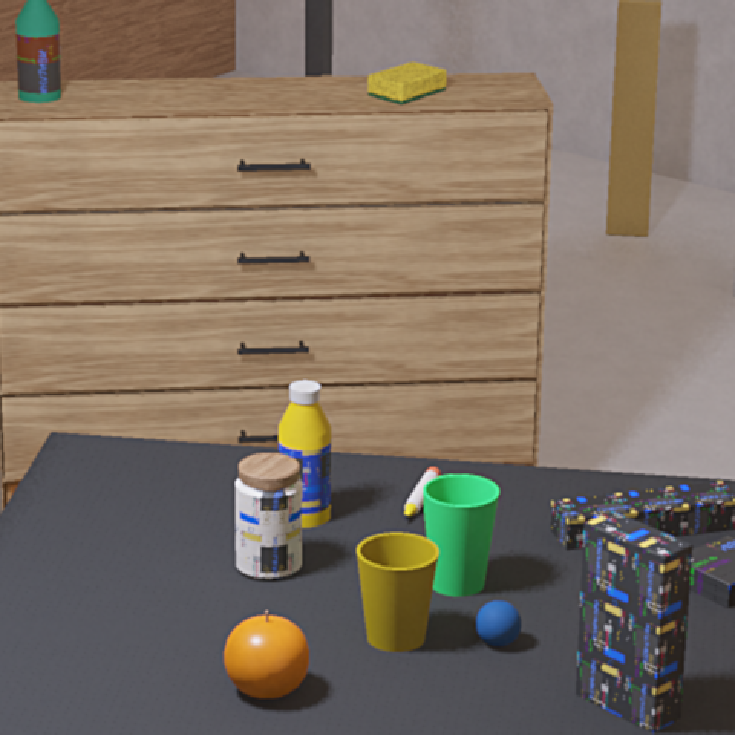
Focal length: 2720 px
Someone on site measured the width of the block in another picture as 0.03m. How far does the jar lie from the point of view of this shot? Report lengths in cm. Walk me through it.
True span ≈ 6.3 cm
Opposite edges: (236, 516), (300, 516)
Span in pixels = 300 - 236 = 64 px
Depth = focal length × true span / span in pixels = 2720 × 6.3 / 64 = 267.8 cm
